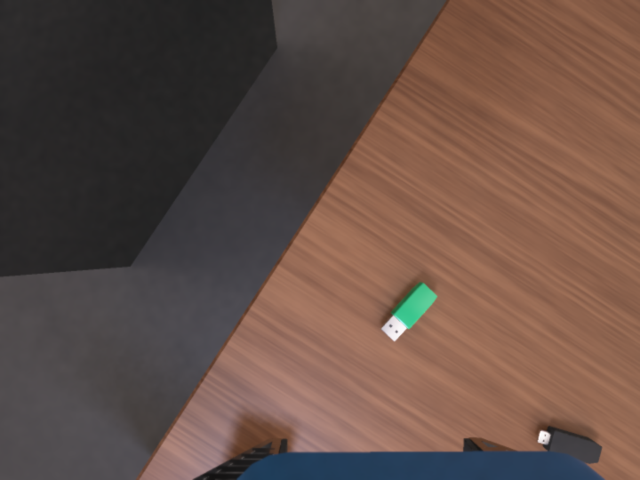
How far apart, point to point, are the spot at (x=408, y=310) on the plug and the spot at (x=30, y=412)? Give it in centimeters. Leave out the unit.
93.8

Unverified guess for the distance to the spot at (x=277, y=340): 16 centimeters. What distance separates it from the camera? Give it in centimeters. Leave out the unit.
25.2

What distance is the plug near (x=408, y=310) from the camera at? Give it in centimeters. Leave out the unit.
24.8

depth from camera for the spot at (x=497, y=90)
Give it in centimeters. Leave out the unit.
26.4

